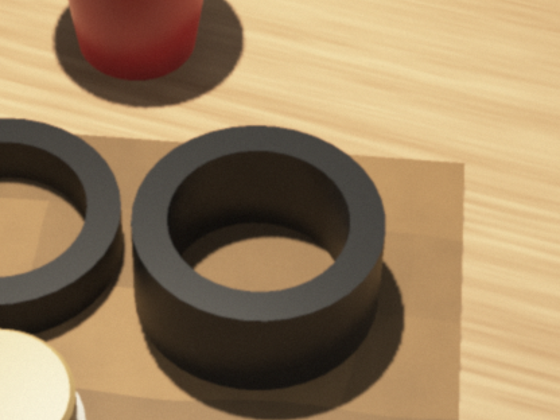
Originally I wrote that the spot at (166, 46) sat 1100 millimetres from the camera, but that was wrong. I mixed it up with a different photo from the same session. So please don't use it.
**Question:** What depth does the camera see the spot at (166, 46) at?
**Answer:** 942 millimetres

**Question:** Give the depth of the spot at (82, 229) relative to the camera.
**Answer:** 867 millimetres

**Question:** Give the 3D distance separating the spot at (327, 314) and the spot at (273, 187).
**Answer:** 86 millimetres

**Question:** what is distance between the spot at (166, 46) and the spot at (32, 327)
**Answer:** 160 millimetres

